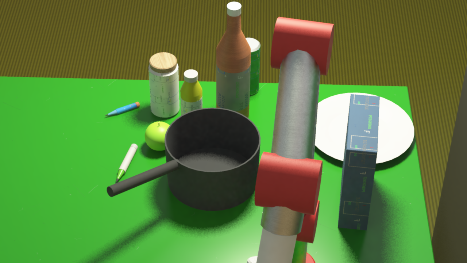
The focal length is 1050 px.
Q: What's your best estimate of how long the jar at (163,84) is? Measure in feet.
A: 0.5 feet
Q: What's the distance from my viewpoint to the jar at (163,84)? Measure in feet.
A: 7.7 feet
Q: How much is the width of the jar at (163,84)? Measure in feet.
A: 0.2 feet
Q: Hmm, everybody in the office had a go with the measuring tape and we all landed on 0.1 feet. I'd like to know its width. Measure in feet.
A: 0.1 feet
